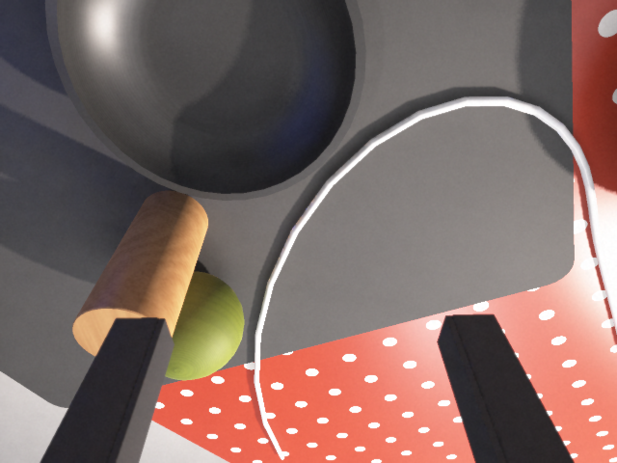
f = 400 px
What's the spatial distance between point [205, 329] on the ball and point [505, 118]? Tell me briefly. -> About 5.8 inches, straight-line.
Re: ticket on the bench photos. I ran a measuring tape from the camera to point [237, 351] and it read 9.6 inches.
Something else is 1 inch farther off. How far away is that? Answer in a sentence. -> Going by the figure you gave, it's 10.6 inches.
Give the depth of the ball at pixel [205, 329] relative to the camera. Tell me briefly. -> Depth: 6.6 inches.
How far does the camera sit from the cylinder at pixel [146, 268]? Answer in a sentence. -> It's 5.3 inches away.
